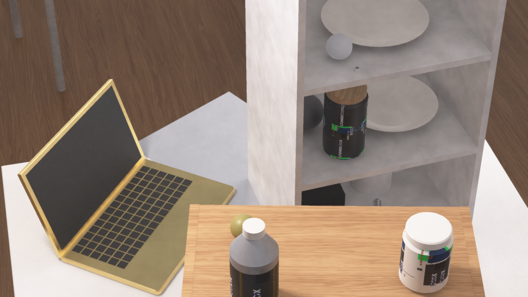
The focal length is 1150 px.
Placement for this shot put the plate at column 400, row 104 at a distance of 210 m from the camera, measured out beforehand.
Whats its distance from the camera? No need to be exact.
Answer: That 210 m doesn't fit this picture. I'd estimate 210 centimeters.
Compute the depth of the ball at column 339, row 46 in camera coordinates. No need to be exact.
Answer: approx. 184 centimeters
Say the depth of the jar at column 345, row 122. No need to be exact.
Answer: approx. 193 centimeters
